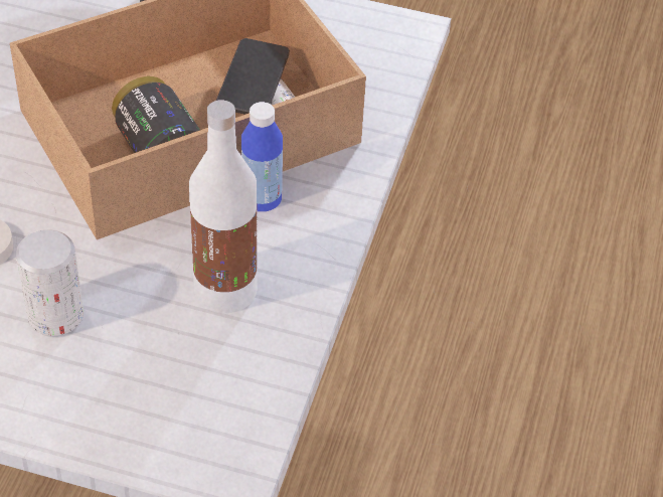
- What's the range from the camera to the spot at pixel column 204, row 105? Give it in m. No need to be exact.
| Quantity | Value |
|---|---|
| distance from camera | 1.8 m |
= 1.8
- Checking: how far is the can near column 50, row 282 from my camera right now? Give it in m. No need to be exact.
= 1.5
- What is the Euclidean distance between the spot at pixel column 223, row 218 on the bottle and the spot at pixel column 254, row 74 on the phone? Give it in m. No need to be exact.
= 0.3
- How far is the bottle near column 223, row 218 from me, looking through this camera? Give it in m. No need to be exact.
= 1.5
